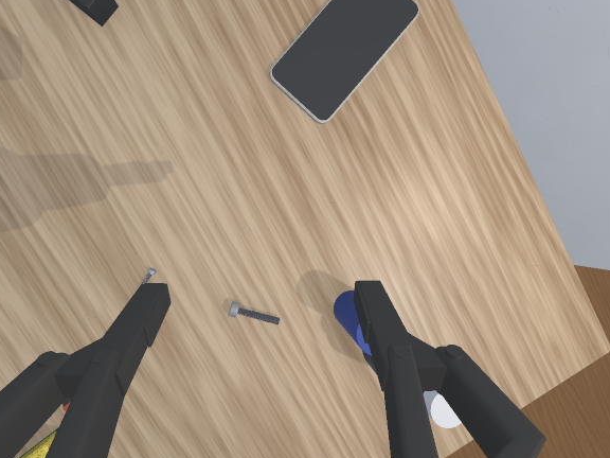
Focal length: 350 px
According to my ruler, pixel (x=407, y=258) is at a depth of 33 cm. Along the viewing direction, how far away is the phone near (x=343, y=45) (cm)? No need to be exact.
31
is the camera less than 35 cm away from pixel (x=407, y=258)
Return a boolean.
True
